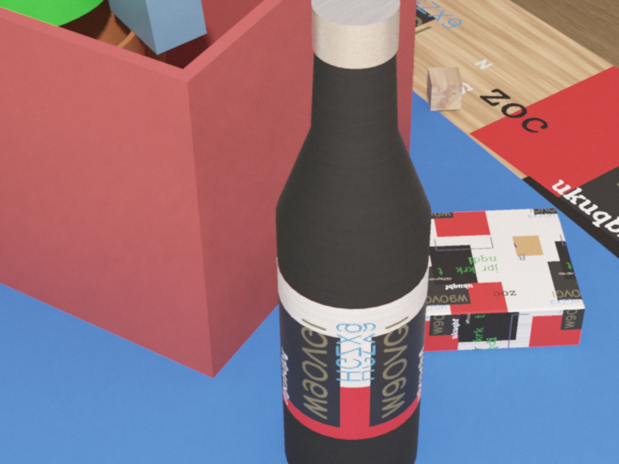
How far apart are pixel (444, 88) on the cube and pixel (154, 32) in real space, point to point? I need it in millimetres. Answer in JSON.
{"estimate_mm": 208}

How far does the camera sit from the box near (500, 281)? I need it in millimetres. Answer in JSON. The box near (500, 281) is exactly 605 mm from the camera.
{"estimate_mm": 605}

